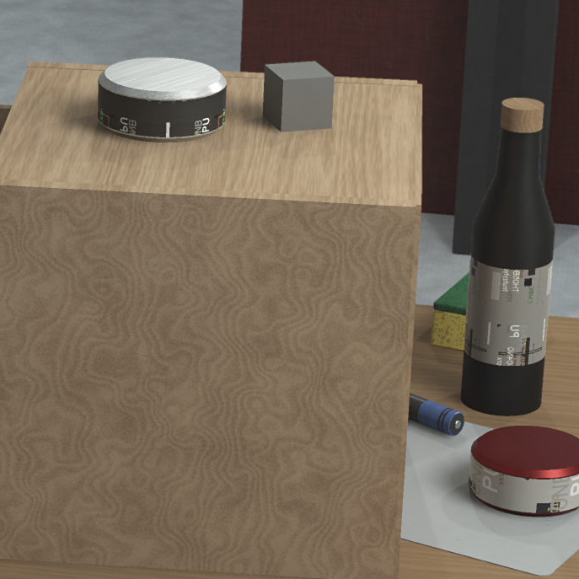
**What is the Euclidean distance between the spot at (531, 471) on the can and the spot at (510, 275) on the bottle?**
0.19 m.

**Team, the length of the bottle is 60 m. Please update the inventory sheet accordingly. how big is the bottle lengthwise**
I think there's been a mix-up: it looks like 0.24 m, not 60 m.

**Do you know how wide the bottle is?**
0.06 m.

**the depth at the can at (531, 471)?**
2.12 m.

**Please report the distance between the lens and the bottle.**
2.26 m.

